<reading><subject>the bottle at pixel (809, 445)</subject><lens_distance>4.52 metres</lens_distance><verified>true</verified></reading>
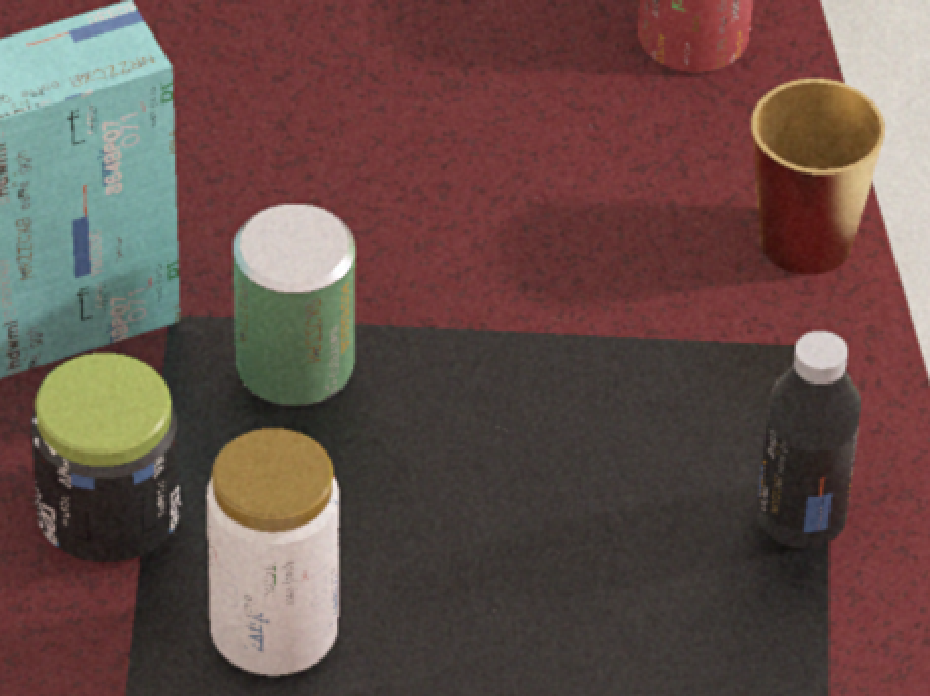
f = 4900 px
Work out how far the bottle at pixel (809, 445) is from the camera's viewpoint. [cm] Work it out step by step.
Depth ≈ 452.0 cm (from the question)
Answer: 452.0 cm
